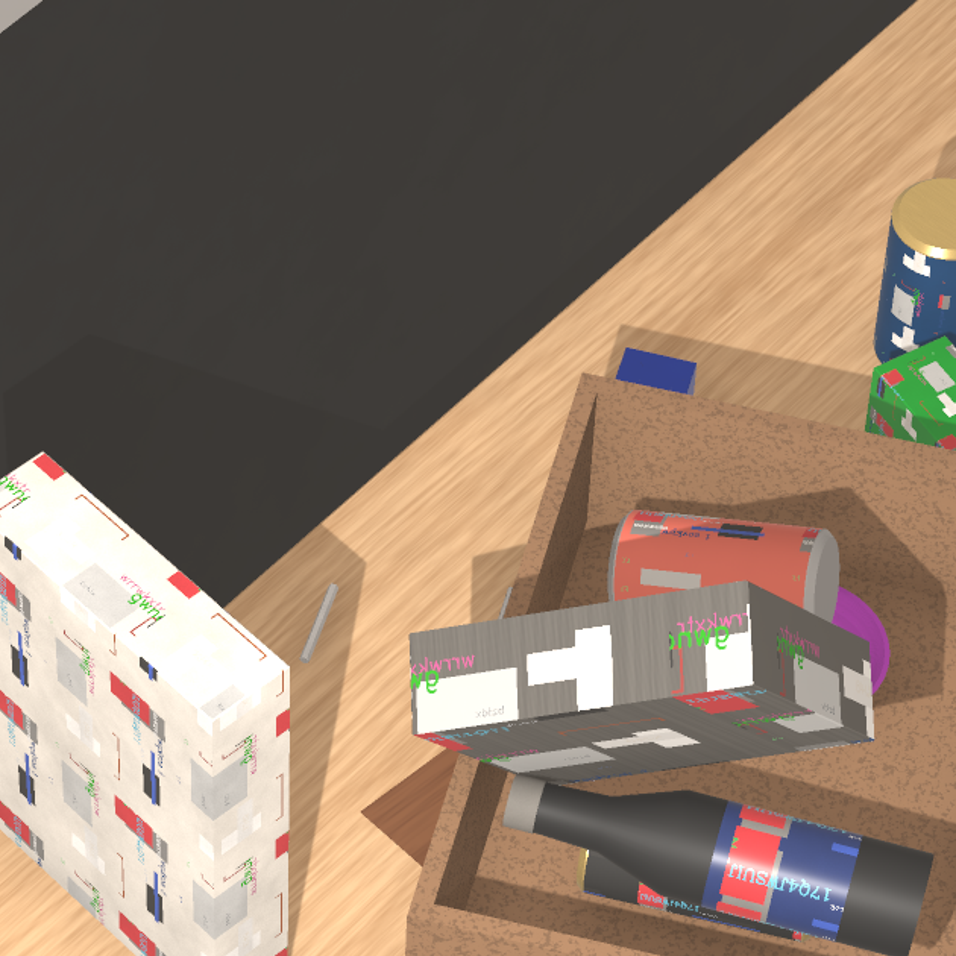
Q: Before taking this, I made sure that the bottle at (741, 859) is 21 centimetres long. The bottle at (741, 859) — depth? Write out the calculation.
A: Physical size = 21.0 cm (from the question)
Opposite edges: (509, 799), (920, 907)
Apparent size = √((920 - 509)² + (907 - 799)²) = 425 px
Focal length ≈ 5100 px
Distance from the camera = focal length × physical size / apparent size = 5100 × 21.0 / 425 = 252.0 cm
